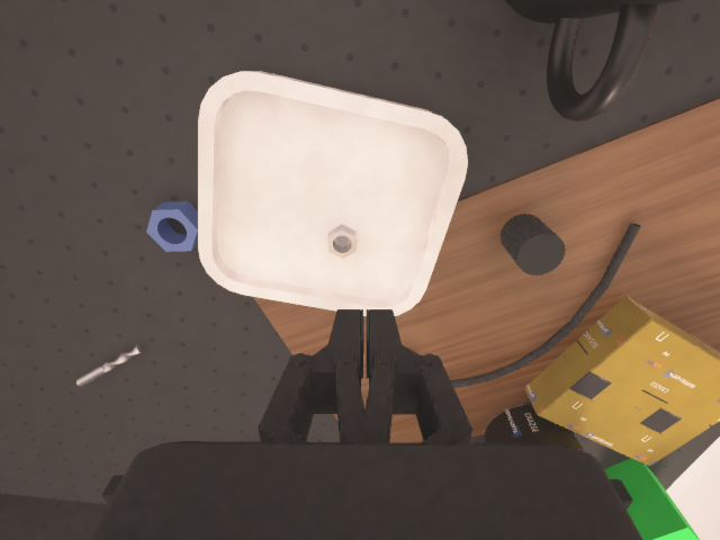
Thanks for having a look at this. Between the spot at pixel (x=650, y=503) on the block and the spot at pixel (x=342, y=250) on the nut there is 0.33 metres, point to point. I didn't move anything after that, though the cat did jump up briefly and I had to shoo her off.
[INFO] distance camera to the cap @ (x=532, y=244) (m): 0.199
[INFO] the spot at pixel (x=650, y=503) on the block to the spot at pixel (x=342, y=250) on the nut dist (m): 0.33
